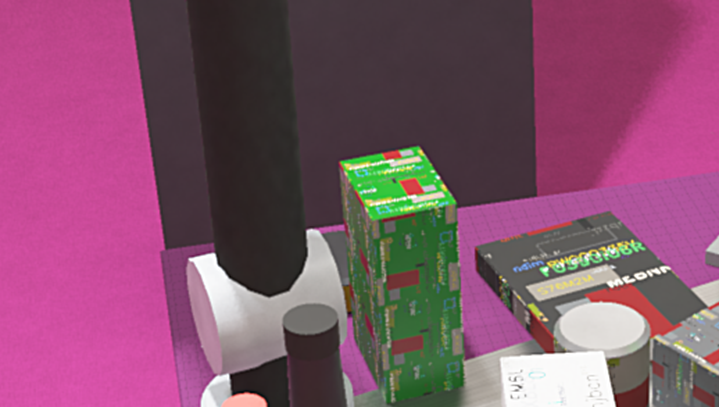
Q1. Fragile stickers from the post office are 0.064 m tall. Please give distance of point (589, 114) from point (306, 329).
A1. Straight line: 2.578 m.

